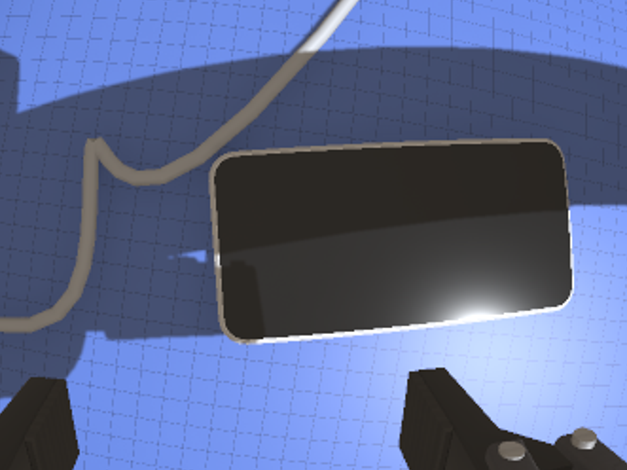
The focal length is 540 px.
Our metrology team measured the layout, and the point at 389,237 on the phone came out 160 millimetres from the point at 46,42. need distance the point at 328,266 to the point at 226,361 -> about 54 millimetres
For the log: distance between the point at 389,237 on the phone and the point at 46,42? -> 160 millimetres
